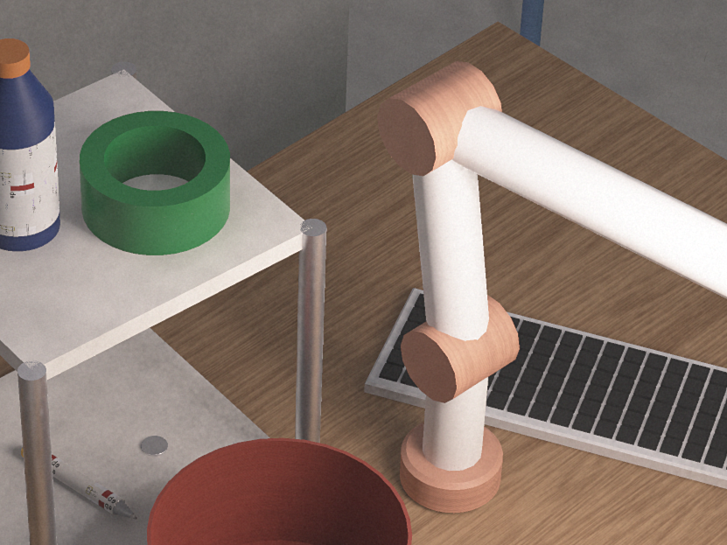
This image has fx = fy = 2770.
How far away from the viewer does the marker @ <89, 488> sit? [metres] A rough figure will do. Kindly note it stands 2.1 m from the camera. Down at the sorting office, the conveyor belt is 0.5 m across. 2.1 m.
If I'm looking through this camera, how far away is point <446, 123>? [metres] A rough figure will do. 1.9 m.
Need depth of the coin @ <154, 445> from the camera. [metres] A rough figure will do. 2.2 m.
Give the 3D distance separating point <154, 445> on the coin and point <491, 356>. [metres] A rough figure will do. 0.3 m.
